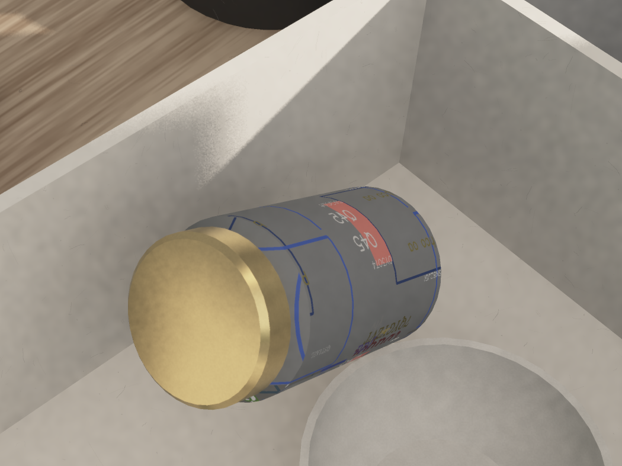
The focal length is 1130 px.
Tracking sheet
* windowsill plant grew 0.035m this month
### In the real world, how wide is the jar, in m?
0.058m

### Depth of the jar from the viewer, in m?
0.339m

